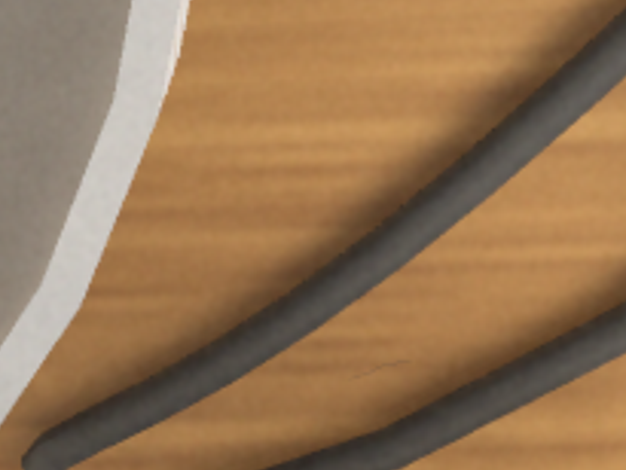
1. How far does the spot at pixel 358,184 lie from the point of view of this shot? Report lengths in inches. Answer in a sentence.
The range from the camera to the spot at pixel 358,184 is 6.2 in.
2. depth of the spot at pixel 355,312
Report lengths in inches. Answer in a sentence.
The spot at pixel 355,312 has a depth from the camera of 6.4 in.
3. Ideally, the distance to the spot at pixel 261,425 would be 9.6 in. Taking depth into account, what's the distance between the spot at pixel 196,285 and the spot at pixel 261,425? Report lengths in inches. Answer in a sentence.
The Euclidean distance from the spot at pixel 196,285 to the spot at pixel 261,425 measures 0.9 in.
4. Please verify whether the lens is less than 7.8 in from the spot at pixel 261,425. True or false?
True
